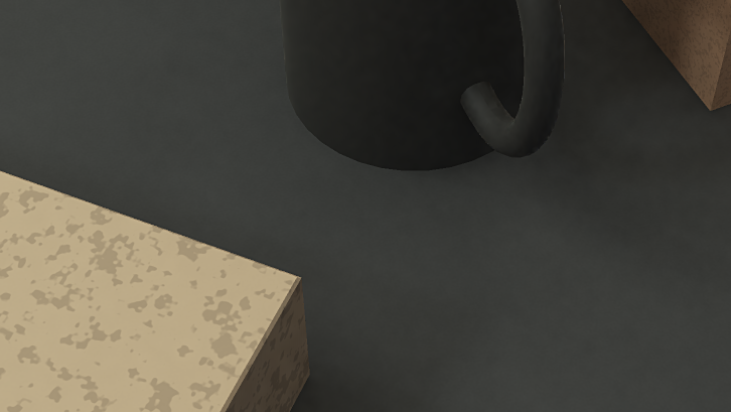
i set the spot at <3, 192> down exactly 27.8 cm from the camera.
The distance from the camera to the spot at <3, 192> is 27.8 cm.
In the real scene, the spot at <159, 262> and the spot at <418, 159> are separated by 7.7 cm, point to point.
